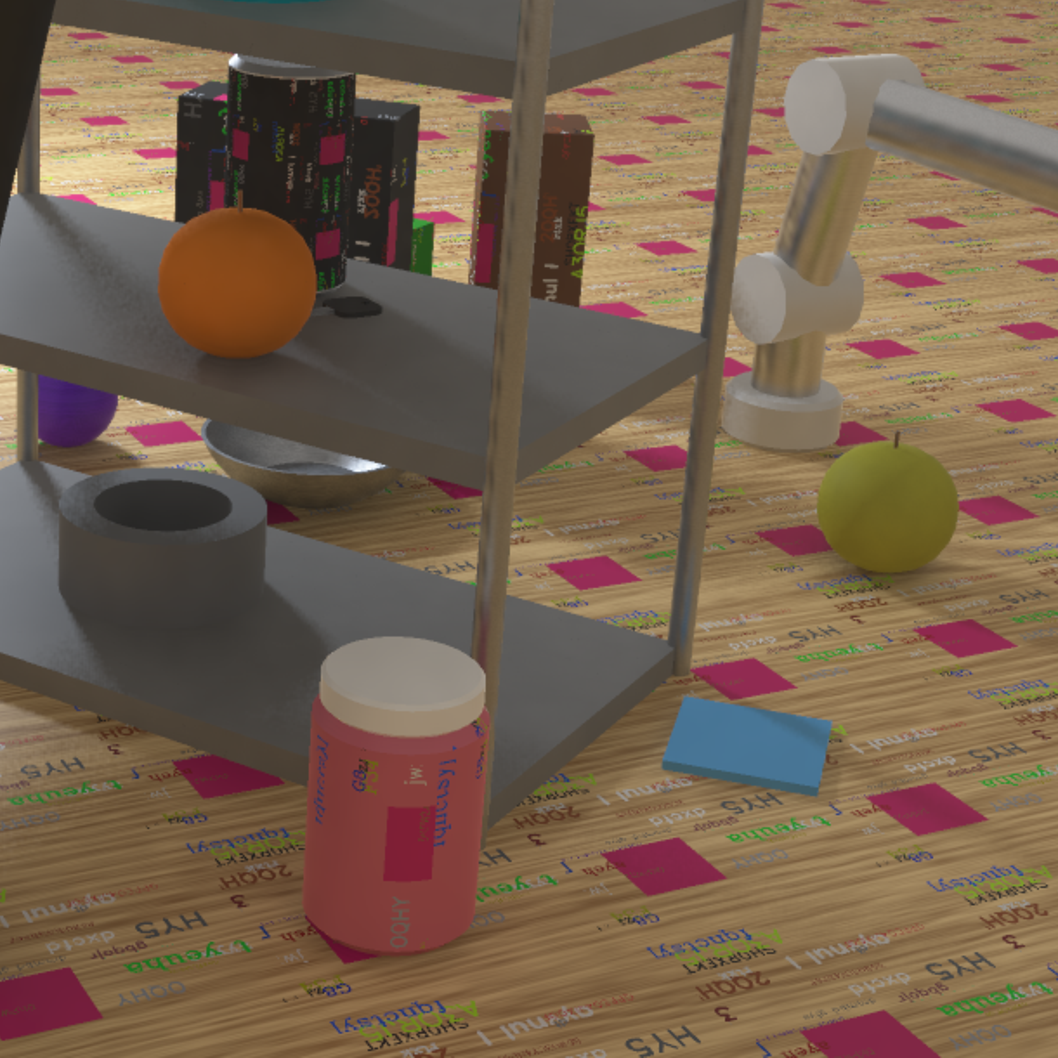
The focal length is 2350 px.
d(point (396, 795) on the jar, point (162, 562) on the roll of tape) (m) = 0.31
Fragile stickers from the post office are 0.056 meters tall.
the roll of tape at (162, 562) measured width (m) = 0.11
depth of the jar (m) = 0.96
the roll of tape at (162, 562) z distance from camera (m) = 1.24
